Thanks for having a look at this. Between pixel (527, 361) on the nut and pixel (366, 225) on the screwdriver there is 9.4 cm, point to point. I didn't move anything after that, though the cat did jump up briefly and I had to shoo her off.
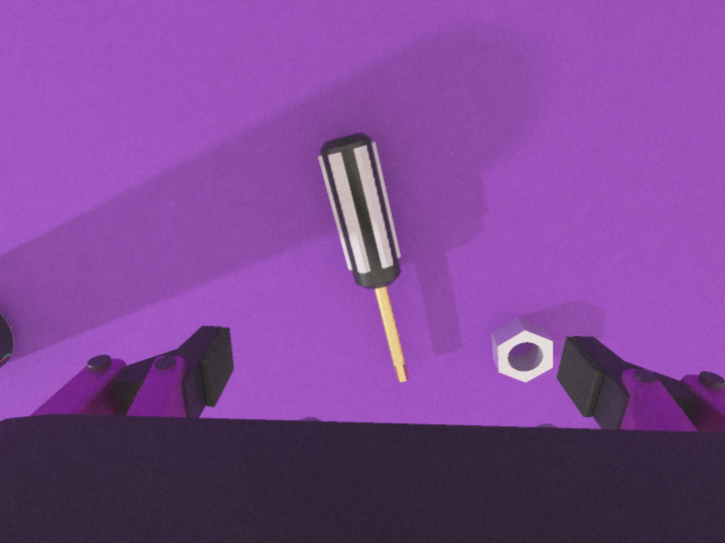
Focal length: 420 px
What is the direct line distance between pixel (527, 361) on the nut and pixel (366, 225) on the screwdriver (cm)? It's 9.4 cm, as stated.
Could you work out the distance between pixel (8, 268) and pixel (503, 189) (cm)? 21.5 cm
